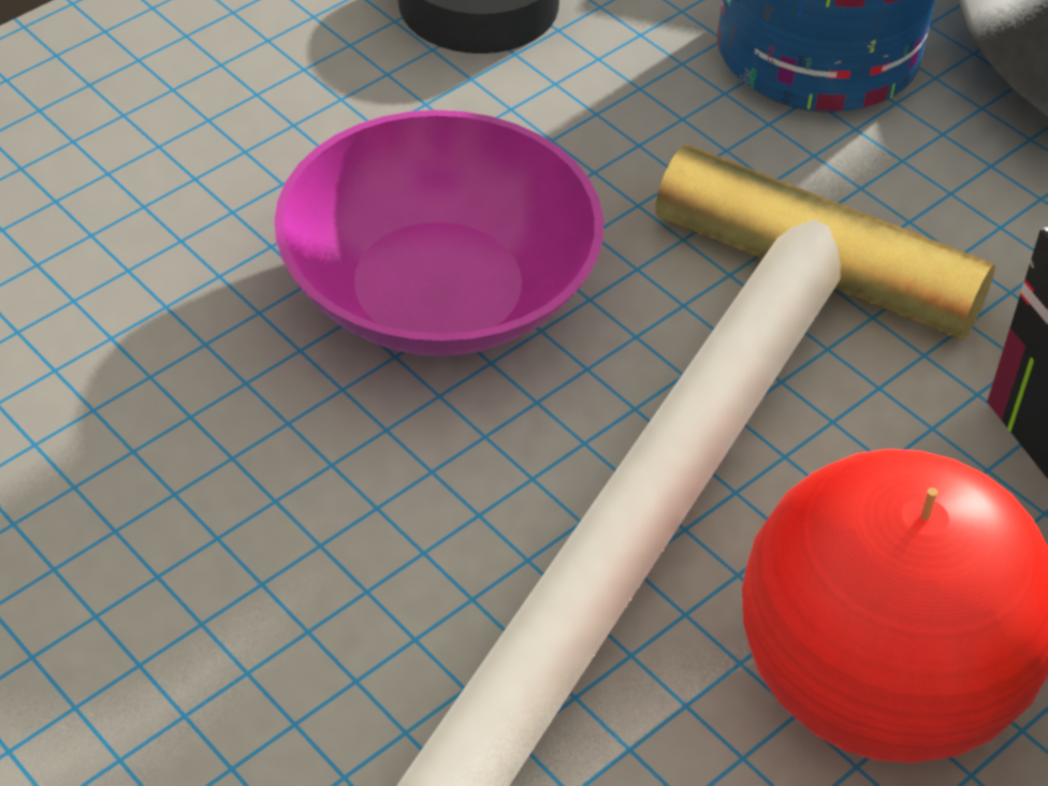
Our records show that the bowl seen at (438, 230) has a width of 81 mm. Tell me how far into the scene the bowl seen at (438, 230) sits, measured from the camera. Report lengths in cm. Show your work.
Actual size = 8.1 cm (as stated)
Endpoints: (277, 243), (602, 221)
Apparent size = sqrt((602 - 277)^2 + (243 - 221)^2) = 326 px
Focal length: about 2100 px
Depth = focal length * actual size / apparent size = 2100 * 8.1 / 326 = 52.2 cm
